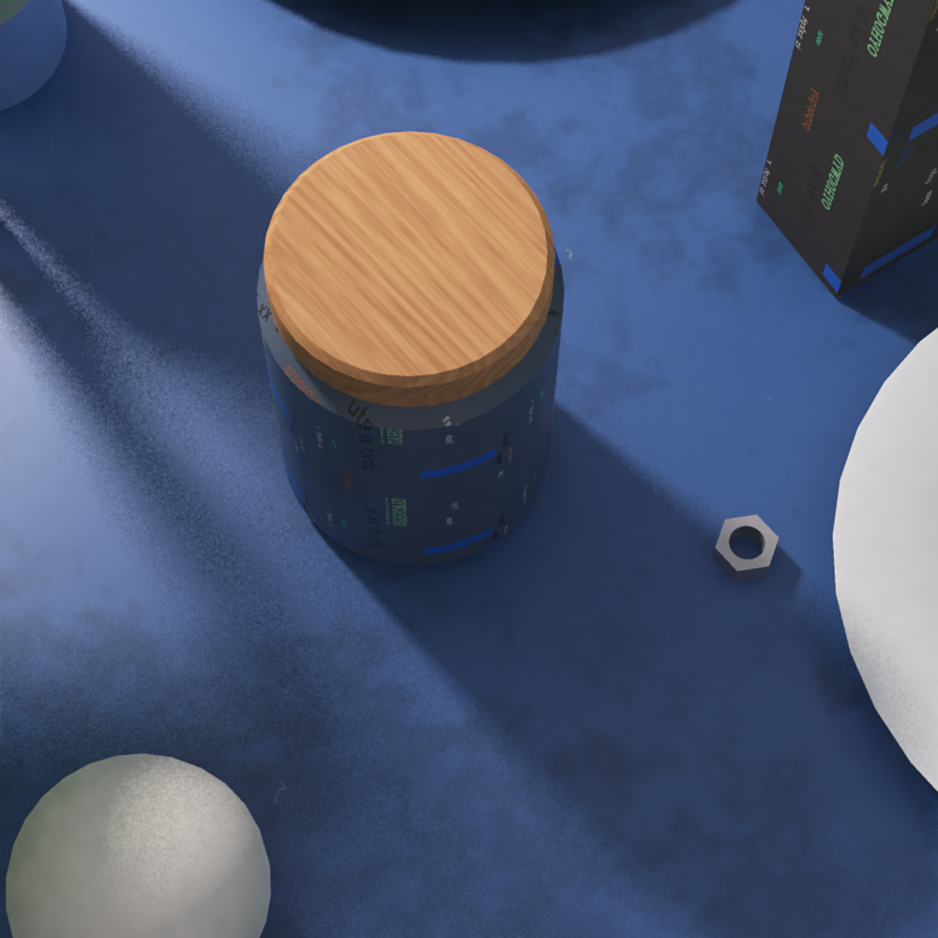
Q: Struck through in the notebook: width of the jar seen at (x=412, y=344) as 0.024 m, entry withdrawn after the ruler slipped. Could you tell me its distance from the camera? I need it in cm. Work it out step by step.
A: Real span ≈ 7.5 cm
Endpoints: (262, 334), (557, 362)
Span in pixels = √((557 − 262)² + (362 − 334)²) = 296 px
Focal length ≈ 2210 px
Depth = focal length × real span ÷ span in pixels = 2210 × 7.5 ÷ 296 = 56.0 cm
